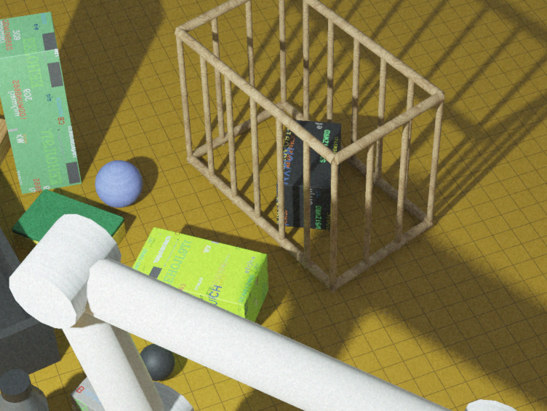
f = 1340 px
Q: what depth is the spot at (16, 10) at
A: 1.88 m from the camera.
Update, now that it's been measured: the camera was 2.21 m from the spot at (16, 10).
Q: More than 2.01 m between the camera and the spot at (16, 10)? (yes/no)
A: yes
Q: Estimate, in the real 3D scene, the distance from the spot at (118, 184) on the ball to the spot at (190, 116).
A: I get 0.22 m.
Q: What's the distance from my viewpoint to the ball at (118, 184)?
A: Depth: 1.85 m.
